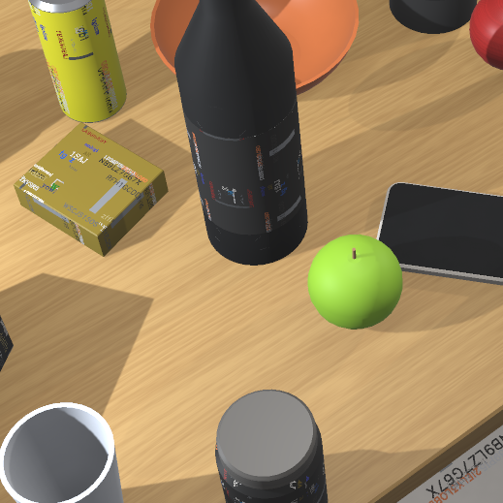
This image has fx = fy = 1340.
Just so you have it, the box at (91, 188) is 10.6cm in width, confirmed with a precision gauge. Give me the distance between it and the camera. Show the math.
True span = 10.6 cm (your figure)
Endpoints: (43, 157), (141, 218)
Span in pixels = √((141 − 43)² + (218 − 157)²) = 115 px
Distance = focal length × true span ÷ span in pixels = 1340 × 10.6 ÷ 115 = 123.5 cm
